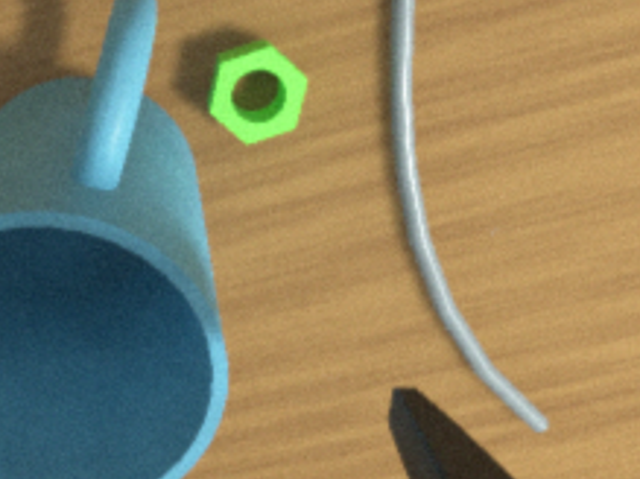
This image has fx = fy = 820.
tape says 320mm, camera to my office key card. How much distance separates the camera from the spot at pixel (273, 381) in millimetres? roughly 296mm
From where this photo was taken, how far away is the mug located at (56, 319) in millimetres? roughly 240mm
